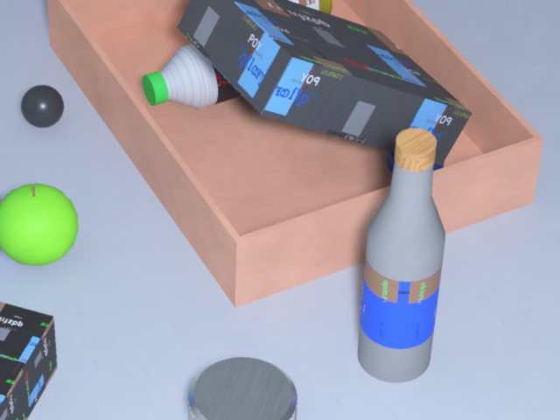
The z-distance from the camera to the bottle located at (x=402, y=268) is 1.4 m.
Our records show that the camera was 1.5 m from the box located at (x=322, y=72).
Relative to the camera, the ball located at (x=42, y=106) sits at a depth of 1.7 m.
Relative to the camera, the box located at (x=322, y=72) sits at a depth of 1.5 m.
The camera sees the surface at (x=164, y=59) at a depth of 1.8 m.
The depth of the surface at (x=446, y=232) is 1.6 m.
